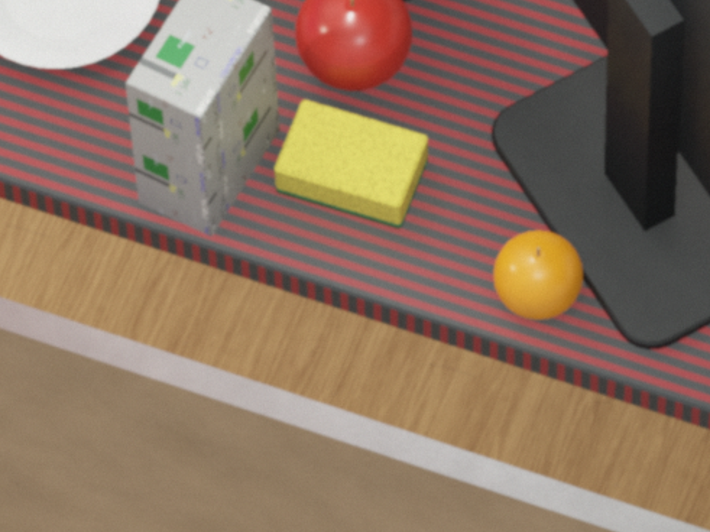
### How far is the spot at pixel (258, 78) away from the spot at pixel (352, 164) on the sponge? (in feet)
0.3 feet.

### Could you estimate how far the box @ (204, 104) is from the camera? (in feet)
14.1 feet.

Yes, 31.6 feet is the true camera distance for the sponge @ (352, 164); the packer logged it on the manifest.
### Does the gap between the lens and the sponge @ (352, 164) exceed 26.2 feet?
Yes.

